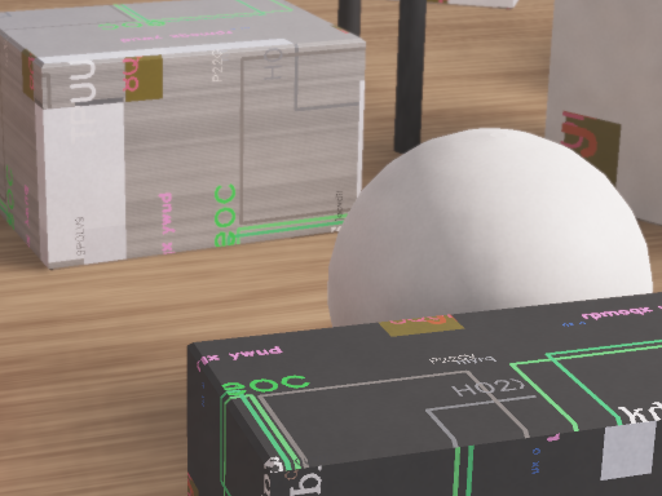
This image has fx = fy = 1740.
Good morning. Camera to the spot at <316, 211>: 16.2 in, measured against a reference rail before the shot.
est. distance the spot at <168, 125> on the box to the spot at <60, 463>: 4.3 in
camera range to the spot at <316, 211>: 16.2 in
